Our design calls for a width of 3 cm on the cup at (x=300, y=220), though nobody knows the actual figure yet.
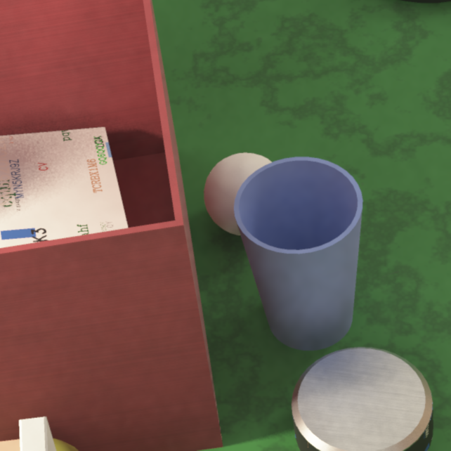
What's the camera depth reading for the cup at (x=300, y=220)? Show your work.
Real span ≈ 7.1 cm
Edges: (251, 269), (359, 235)
Span in the image = √((359 - 251)² + (269 - 235)²) = 113 px
Focal length ≈ 1940 px
Distance = focal length · real span / span in the image = 1940 · 7.1 / 113 = 121.9 cm
